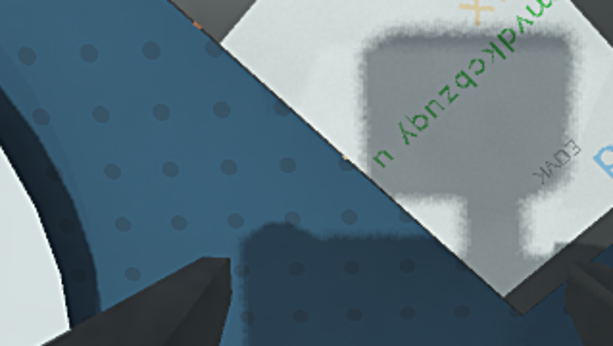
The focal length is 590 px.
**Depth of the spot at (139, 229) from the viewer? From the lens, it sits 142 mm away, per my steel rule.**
Depth: 142 mm.

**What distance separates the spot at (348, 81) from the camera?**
105 mm from the camera.

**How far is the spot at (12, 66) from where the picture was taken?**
It's 131 mm away.

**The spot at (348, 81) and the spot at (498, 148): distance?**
I get 30 mm.

